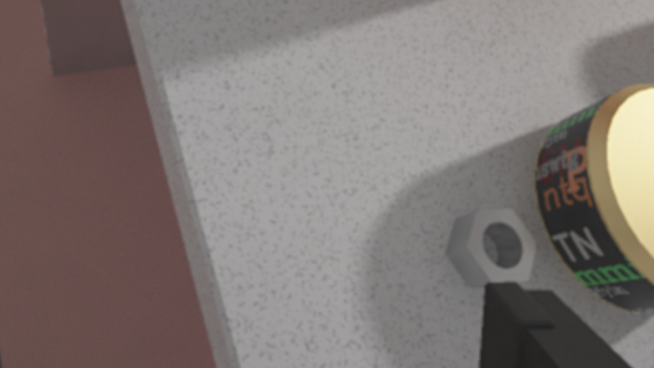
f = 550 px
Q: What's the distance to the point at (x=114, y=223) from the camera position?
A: Depth: 37.7 inches.
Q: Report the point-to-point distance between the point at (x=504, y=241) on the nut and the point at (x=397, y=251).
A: They're about 1.7 inches apart.
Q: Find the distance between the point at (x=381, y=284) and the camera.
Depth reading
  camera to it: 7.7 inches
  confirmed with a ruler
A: No need to estimate: it's 7.7 inches.
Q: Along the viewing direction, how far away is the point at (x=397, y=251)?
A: It's 7.9 inches away.
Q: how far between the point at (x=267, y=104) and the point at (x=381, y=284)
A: 3 inches
